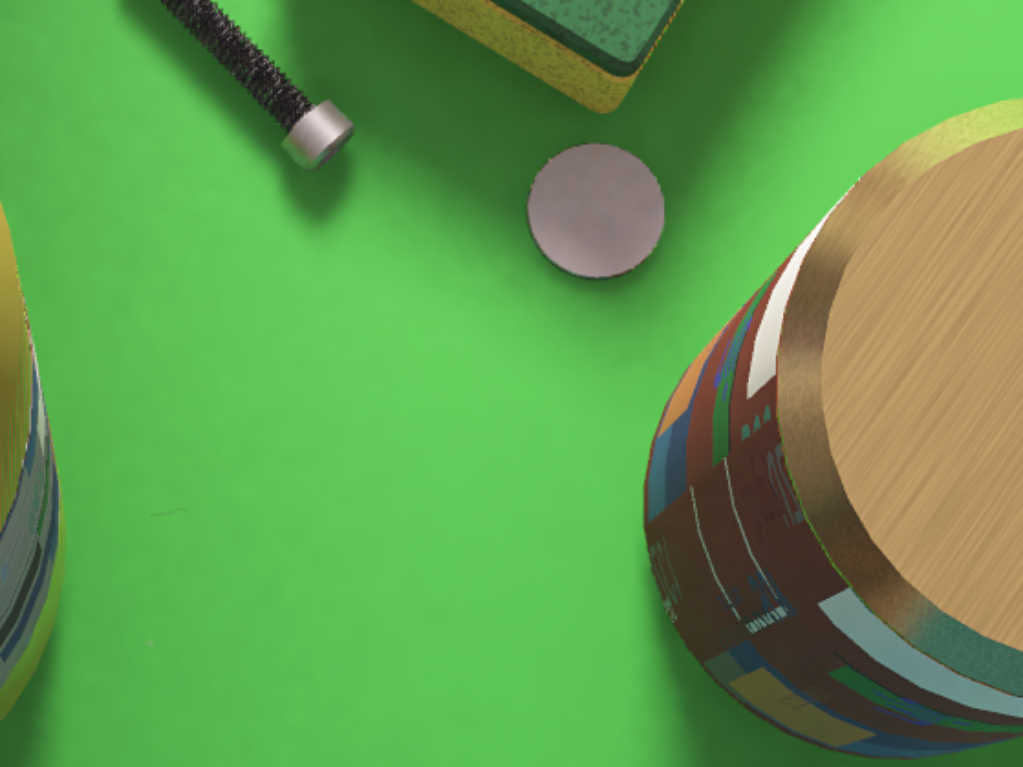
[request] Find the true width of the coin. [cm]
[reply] Looks like 1.9 cm.
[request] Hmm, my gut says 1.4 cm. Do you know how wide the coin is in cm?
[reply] The coin: about 1.9 cm.
